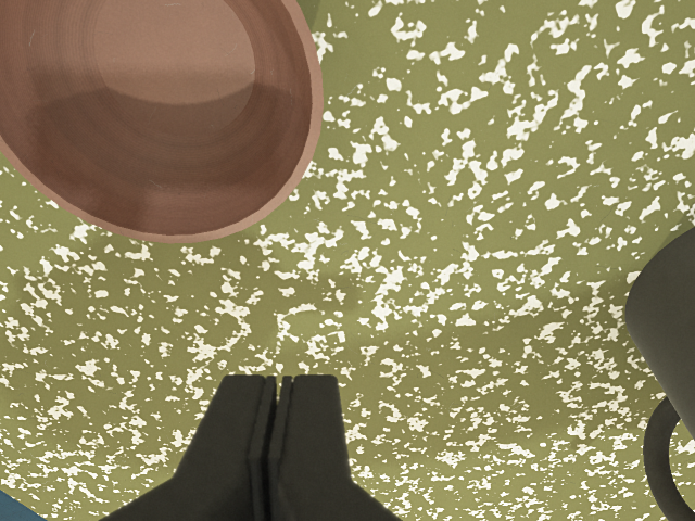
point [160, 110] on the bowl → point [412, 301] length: 122 millimetres
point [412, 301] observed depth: 232 millimetres
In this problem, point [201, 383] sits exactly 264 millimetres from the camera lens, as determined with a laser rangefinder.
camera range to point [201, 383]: 264 millimetres
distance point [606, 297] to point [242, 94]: 169 millimetres
